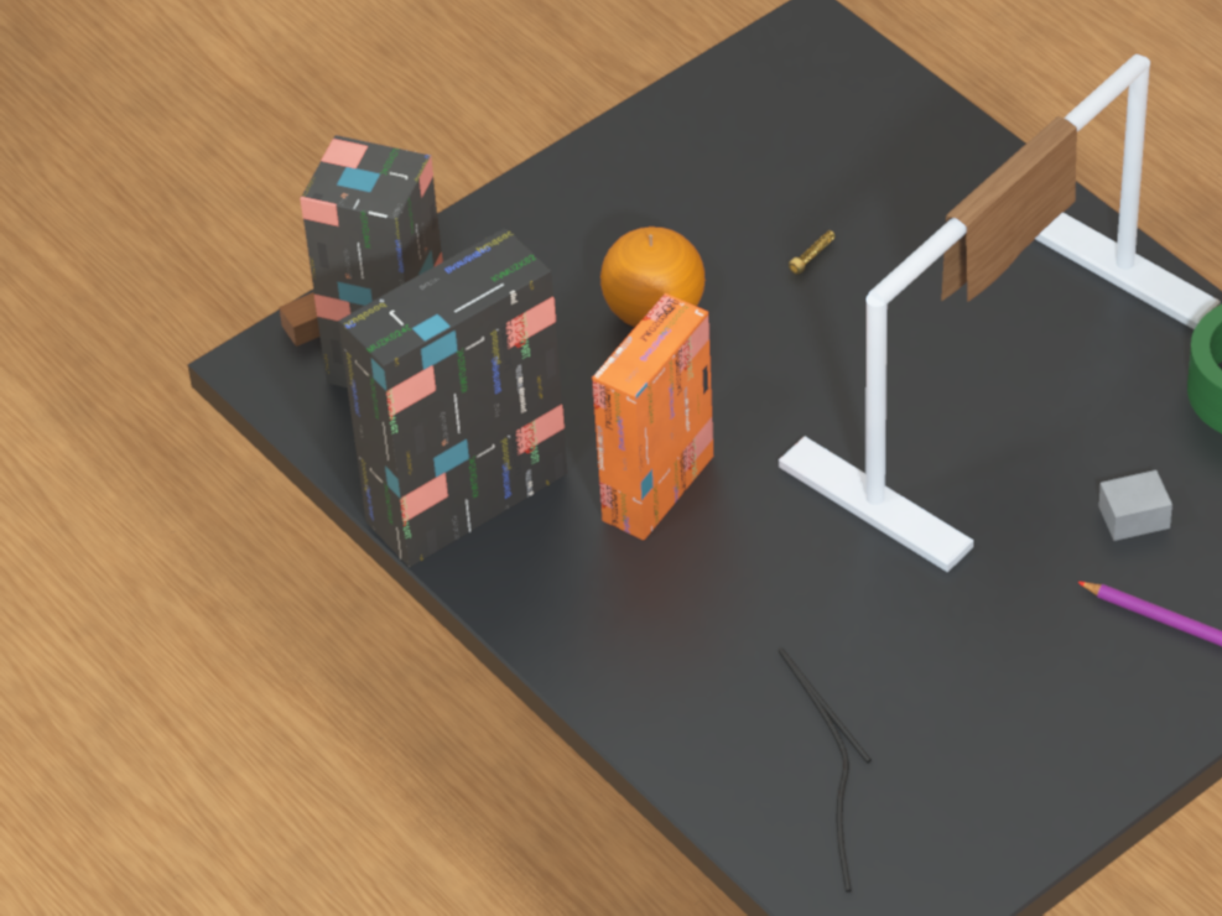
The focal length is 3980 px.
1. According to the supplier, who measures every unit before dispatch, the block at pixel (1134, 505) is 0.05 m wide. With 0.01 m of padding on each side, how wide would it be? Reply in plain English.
That would be 0.07 m.
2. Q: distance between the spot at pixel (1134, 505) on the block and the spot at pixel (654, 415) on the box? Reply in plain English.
0.37 m
